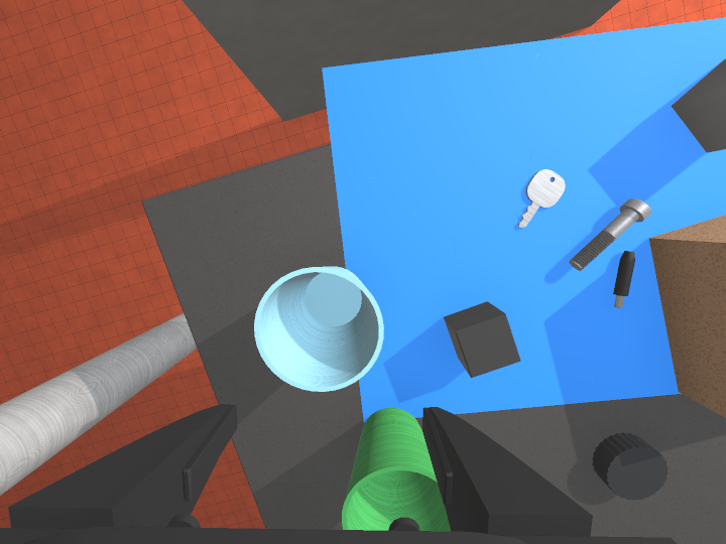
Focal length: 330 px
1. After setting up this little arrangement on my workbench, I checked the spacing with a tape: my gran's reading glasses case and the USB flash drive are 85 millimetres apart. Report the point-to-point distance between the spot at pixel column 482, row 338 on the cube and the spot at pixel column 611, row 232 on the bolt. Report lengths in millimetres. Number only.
132
